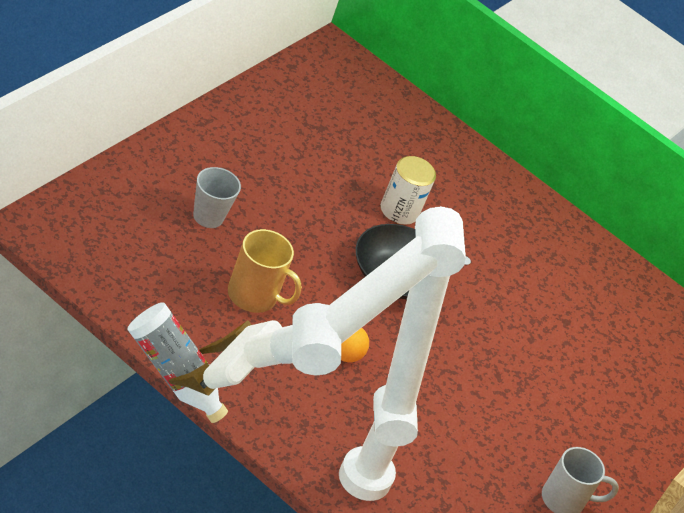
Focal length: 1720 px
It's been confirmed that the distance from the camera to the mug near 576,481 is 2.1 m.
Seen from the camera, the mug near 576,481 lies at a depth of 2.1 m.
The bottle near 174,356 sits 1.91 m from the camera.
